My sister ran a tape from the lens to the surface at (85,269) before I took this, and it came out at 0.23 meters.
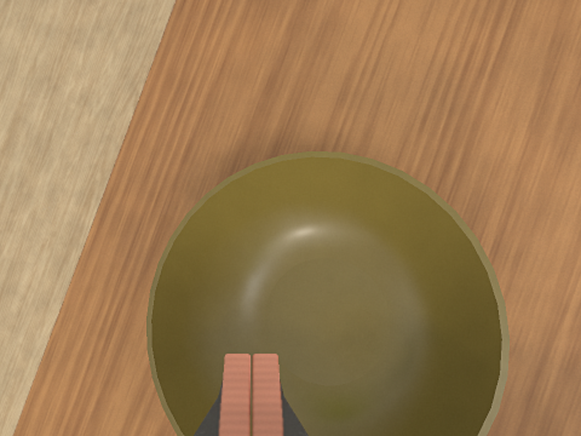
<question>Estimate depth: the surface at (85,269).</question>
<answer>0.23 meters.</answer>
